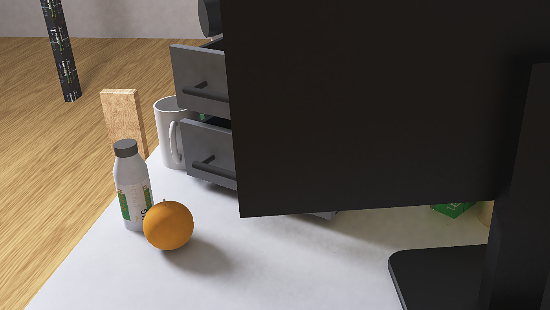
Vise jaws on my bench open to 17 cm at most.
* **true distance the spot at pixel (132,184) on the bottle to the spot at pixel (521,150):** 46.8 cm.
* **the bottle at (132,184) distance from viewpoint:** 70.8 cm.
